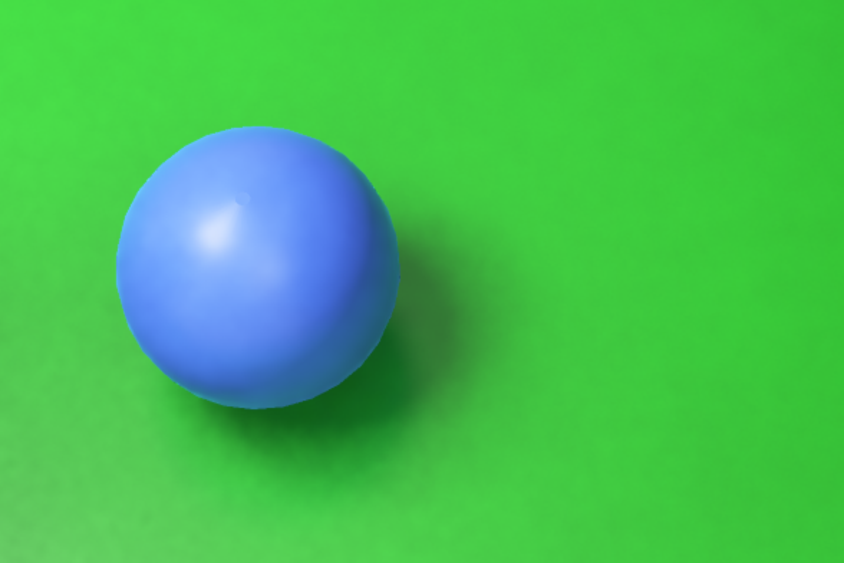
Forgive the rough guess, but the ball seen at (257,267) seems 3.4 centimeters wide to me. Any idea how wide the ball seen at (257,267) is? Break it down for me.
Depth: about 61.1 cm
Endpoints: (159, 367), (358, 168)
Apparent size = sqrt((358 - 159)^2 + (367 - 168)^2) = 281 px
Focal length: about 3100 px
True size = depth * apparent size / focal length = 61.1 * 281 / 3100 = 5.5 cm
